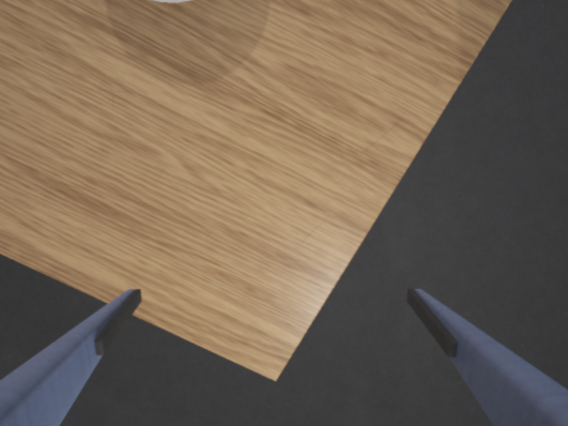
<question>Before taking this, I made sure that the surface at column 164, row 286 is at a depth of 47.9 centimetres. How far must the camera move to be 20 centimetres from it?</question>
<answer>It works out to 27.9 centimetres.</answer>
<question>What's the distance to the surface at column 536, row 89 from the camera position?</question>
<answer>It's 137 centimetres away.</answer>
